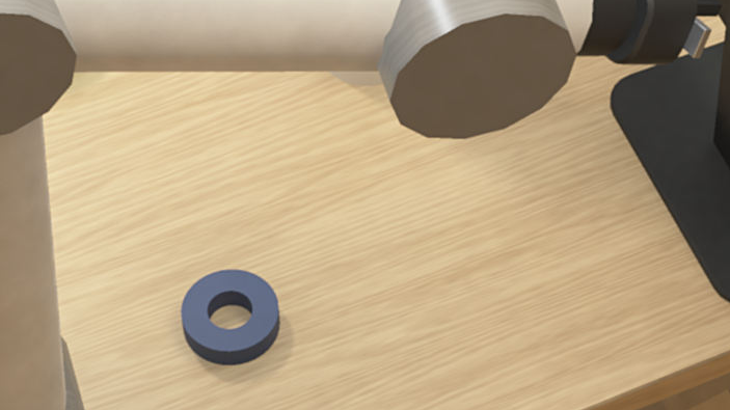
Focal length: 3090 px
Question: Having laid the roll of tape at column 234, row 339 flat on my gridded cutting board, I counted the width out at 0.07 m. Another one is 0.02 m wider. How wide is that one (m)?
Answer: 0.09 m.

